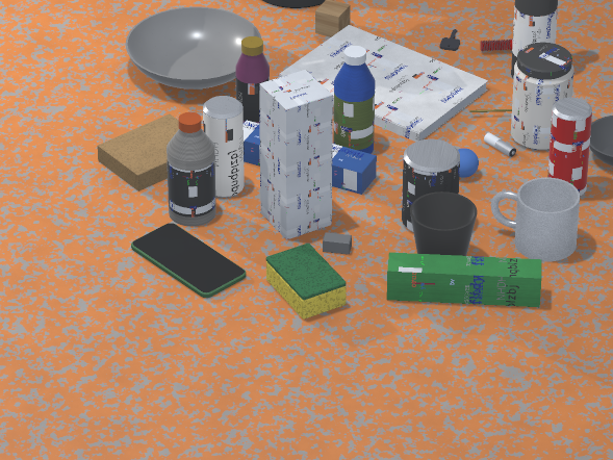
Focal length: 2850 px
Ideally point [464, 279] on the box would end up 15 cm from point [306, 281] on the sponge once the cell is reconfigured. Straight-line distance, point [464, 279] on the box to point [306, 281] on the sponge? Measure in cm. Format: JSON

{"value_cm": 20}

